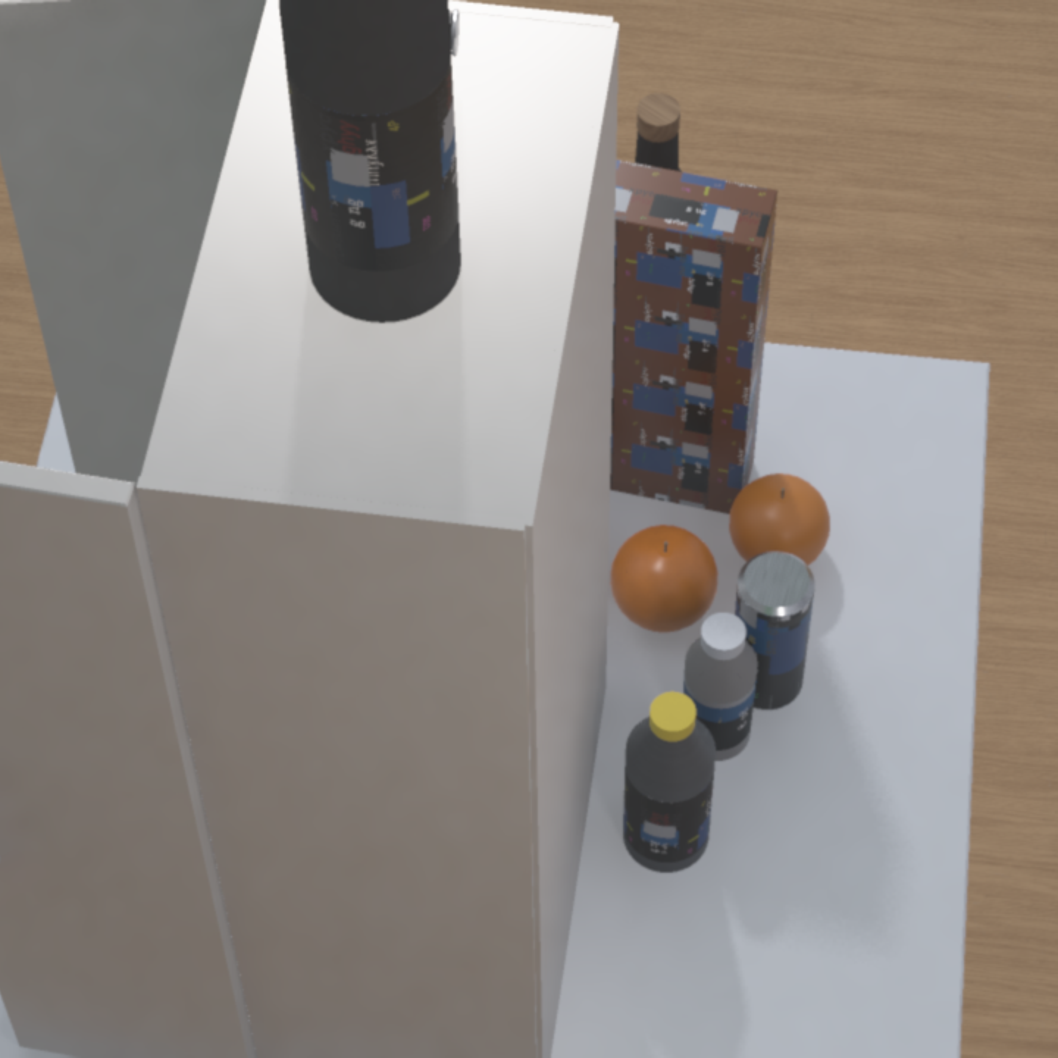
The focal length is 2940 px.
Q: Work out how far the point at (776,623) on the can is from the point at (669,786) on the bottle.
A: 0.5 ft
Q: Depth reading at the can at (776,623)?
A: 6.6 ft
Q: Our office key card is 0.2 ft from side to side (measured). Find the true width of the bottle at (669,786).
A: 0.2 ft
